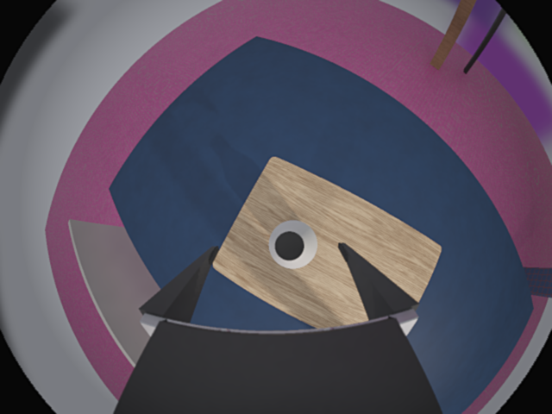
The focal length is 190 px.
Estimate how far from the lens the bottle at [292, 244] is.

The distance between the lens and the bottle at [292, 244] is 18 cm.

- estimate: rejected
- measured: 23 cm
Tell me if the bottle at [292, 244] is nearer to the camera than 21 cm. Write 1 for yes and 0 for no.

0

